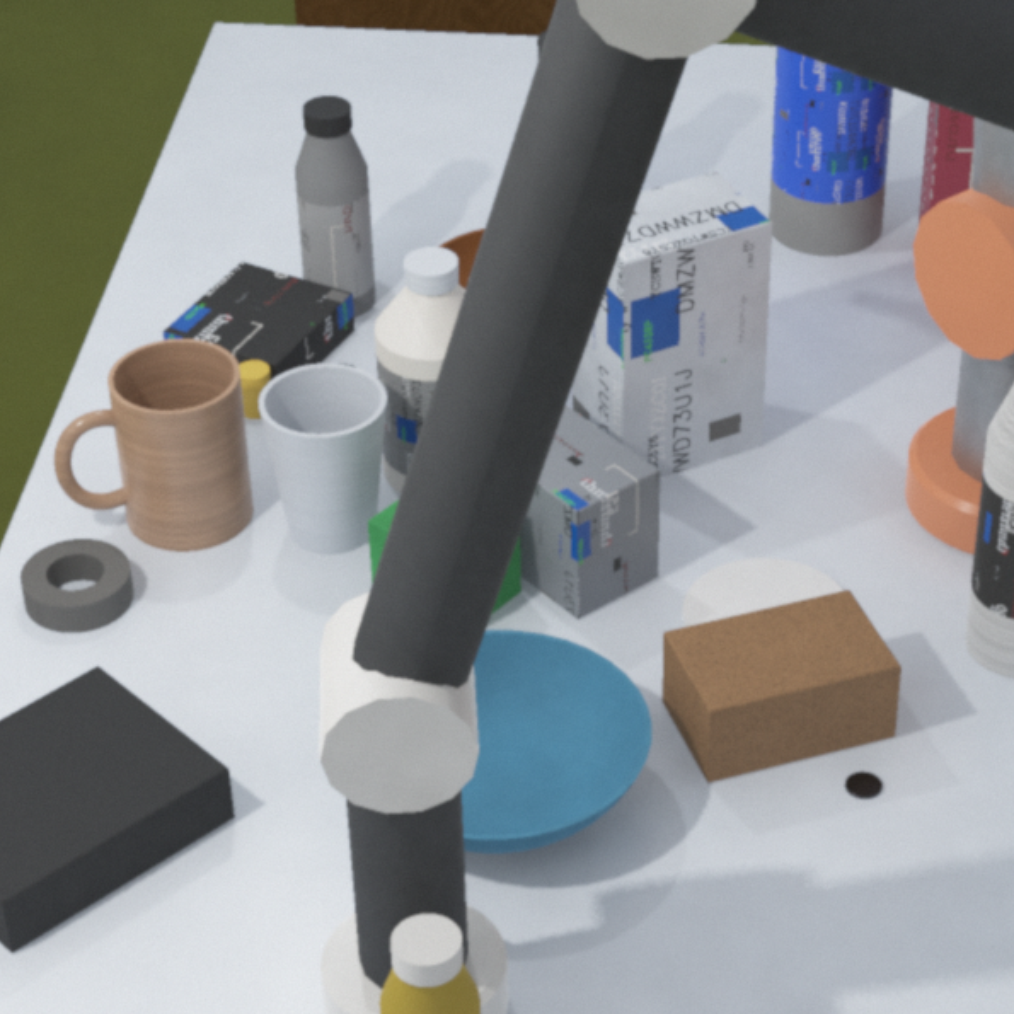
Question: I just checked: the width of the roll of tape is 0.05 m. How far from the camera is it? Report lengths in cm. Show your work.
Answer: Actual span = 5.0 cm (given)
Endpoints: (22, 593), (130, 578)
Span in the image = √((130 - 22)² + (593 - 578)²) = 109 px
Focal length ≈ 2760 px
Depth = focal length × actual span / span in the image = 2760 × 5.0 / 109 = 126.6 cm
